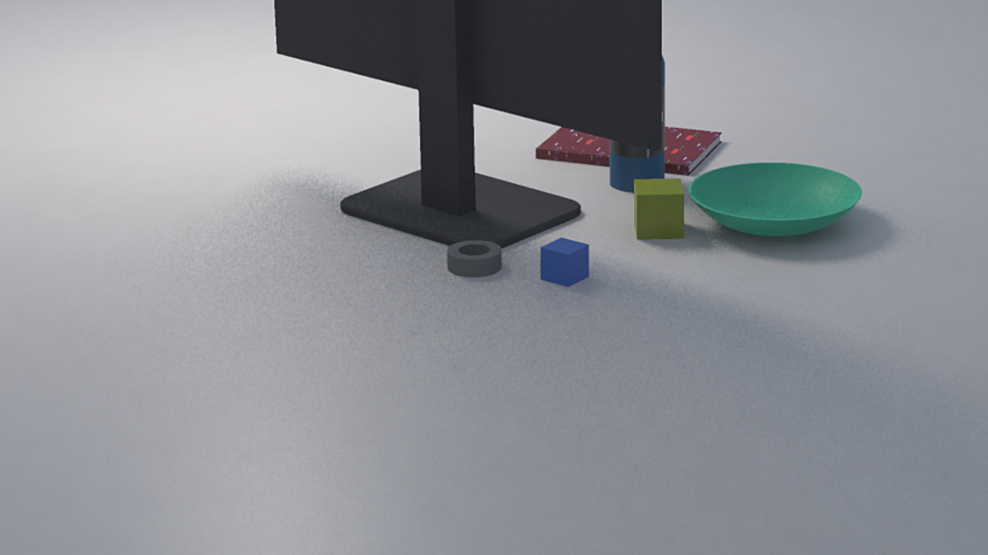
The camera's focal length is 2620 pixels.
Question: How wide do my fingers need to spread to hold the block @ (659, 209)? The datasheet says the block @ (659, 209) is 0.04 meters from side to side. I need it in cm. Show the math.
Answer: True size ~ 4.0 cm, as given
No estimate is needed, so the answer is 4.0 cm.
